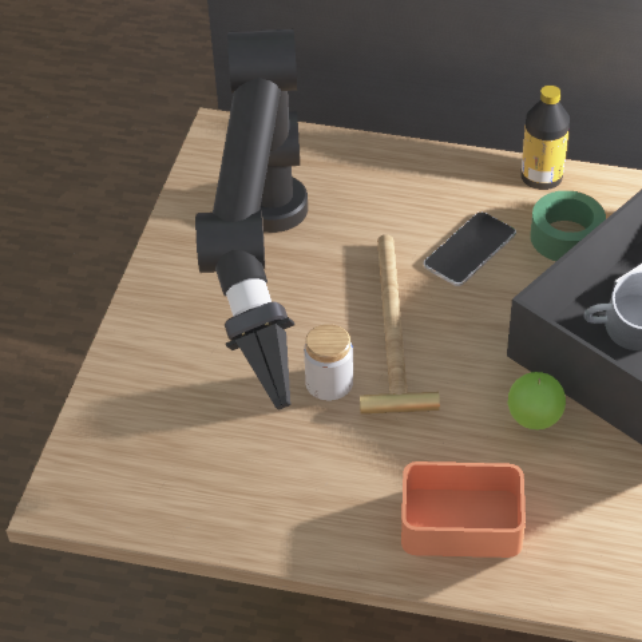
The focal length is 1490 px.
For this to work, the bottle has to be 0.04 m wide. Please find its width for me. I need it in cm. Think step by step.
Distance ~ 233.1 cm
Edge pixels: (525, 135), (566, 140)
Size in the image = sqrt((566 - 525)**2 + (140 - 135)**2) = 41 px
Physical size = distance * size in the image / focal length = 233.1 * 41 / 1490 = 6.4 cm
